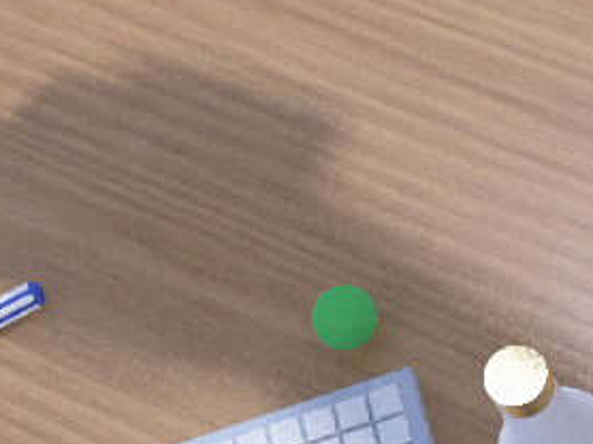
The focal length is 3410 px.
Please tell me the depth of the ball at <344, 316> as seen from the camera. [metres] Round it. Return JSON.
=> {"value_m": 1.8}
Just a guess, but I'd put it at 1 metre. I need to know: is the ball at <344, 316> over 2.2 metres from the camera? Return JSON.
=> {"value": false}
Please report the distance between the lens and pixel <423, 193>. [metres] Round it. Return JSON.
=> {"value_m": 1.9}
